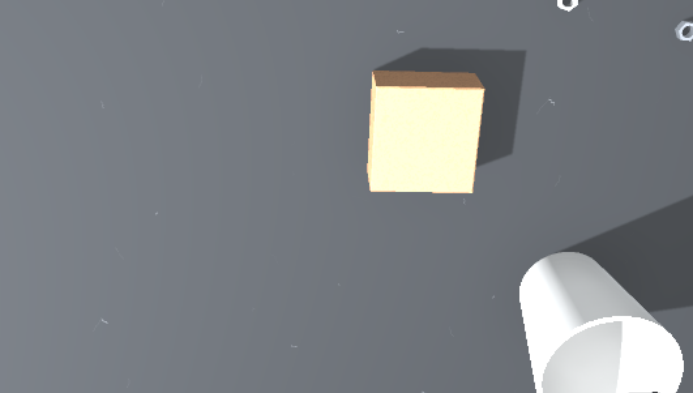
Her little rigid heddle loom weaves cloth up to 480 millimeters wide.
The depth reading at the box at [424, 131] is 416 millimeters.
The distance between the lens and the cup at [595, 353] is 482 millimeters.
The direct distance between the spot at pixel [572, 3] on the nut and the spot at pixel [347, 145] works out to 147 millimeters.
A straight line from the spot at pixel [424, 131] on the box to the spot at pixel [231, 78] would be 112 millimeters long.
